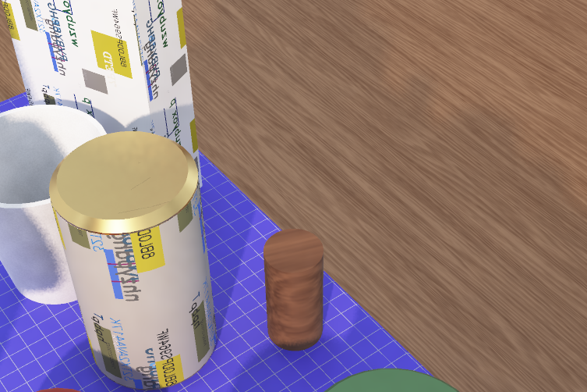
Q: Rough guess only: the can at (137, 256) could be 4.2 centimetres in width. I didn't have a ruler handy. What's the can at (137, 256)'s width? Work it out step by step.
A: Depth ≈ 44.5 cm
Edges: (70, 268), (207, 252)
Size in the image = √((207 − 70)² + (268 − 252)²) = 138 px
Focal length ≈ 970 px
Physical size = depth × size in the image / focal length = 44.5 × 138 / 970 = 6.3 cm
